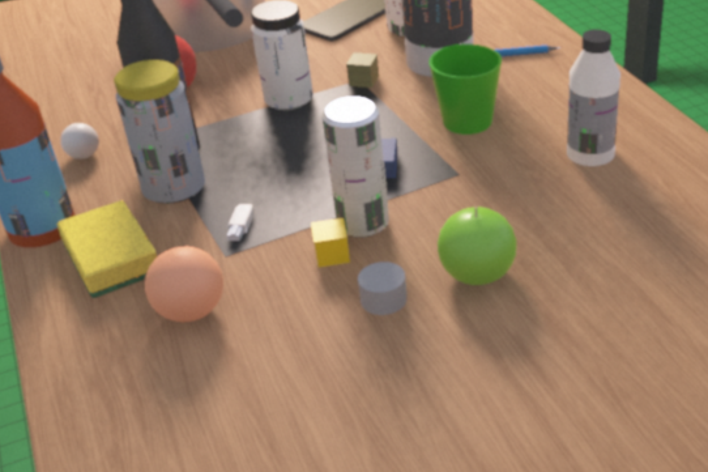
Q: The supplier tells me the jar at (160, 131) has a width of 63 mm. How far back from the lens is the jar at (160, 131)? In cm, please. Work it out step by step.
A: True span = 6.3 cm (given)
Endpoints: (127, 140), (190, 124)
Span in pixels = sqrt((190 - 127)**2 + (140 - 124)**2) = 65 px
Focal length ~ 980 px
Depth = focal length * true span / span in pixels = 980 * 6.3 / 65 = 95.0 cm
